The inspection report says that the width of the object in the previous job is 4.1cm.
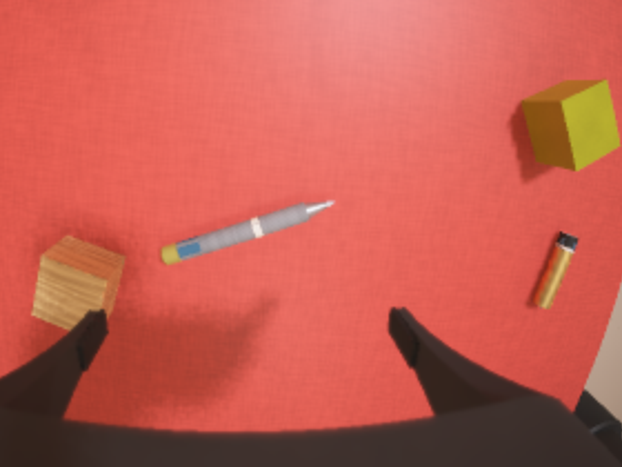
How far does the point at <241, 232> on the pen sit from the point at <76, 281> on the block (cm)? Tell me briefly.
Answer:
8.8cm or so.
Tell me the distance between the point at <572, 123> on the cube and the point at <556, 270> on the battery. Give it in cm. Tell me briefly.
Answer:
Estimated: 10.1cm.
